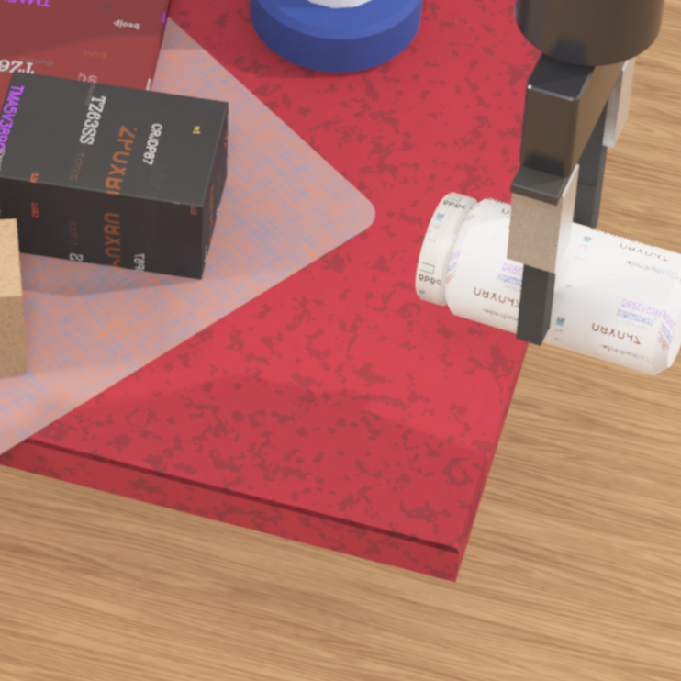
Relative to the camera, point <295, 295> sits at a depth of 5 feet.
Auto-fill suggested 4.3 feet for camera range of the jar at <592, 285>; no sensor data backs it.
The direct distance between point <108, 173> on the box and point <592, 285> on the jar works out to 0.9 feet.
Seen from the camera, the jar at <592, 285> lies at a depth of 4.5 feet.
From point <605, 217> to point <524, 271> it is 3.5 feet.
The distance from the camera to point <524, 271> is 4.4 feet.
